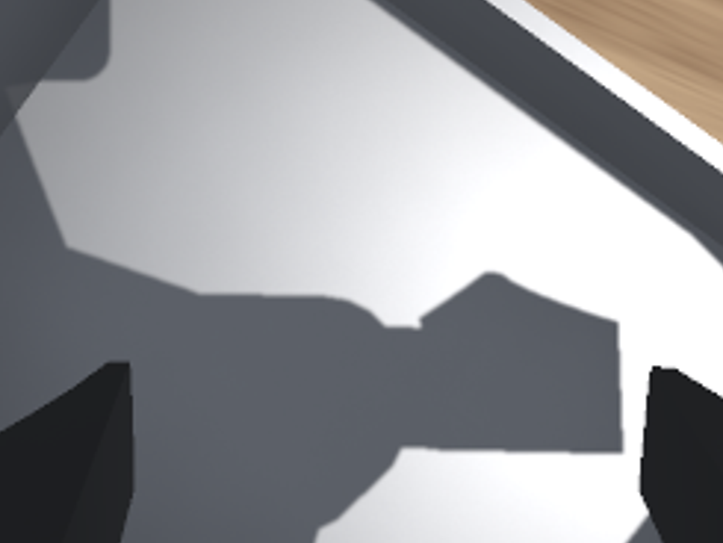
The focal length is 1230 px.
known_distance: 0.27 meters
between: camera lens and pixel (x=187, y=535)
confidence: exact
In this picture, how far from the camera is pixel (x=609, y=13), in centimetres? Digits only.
26.4
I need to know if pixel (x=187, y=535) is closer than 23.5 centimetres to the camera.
No
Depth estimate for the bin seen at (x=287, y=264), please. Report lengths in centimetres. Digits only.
26.5
